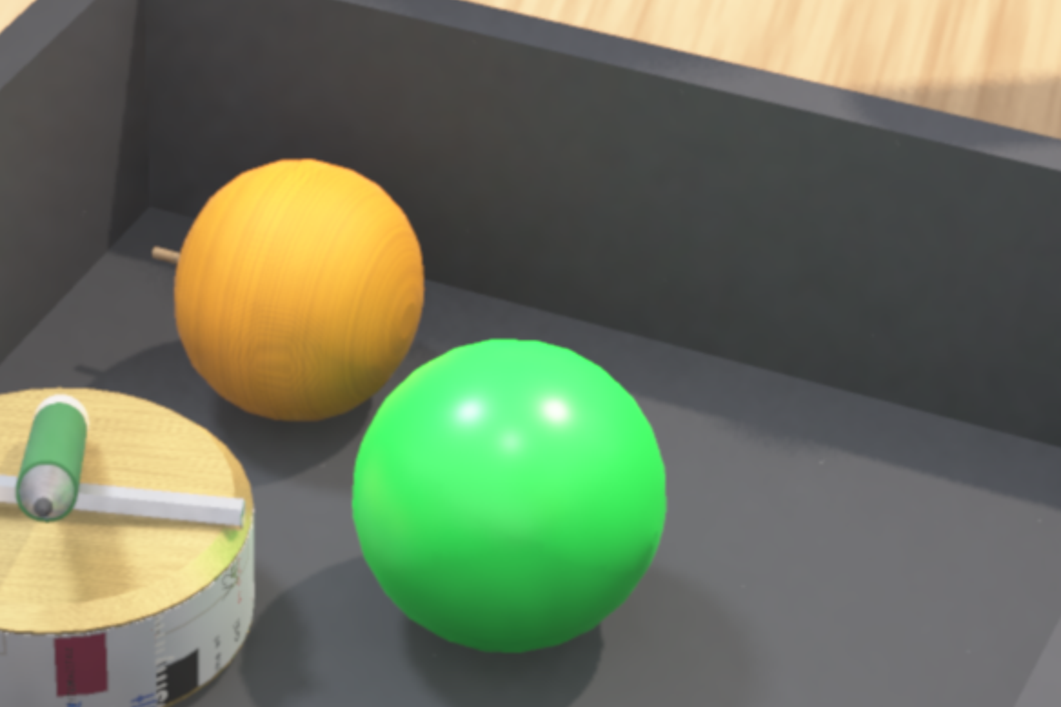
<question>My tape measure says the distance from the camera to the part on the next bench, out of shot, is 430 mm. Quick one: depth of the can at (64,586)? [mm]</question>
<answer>743</answer>
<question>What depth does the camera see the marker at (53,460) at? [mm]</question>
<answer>681</answer>
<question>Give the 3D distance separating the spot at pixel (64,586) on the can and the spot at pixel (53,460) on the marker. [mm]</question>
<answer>65</answer>
